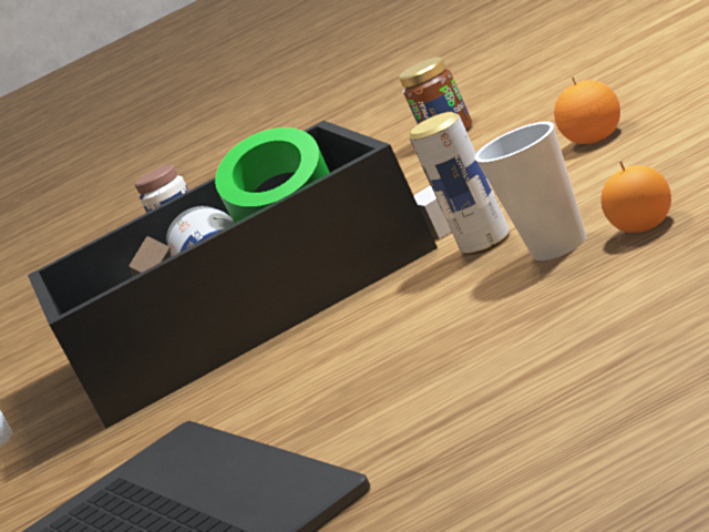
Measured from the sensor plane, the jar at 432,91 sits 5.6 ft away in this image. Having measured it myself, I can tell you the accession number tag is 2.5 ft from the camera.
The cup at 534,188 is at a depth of 4 ft.
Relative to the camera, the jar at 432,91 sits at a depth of 5.6 ft.
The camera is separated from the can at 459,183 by 4.3 ft.
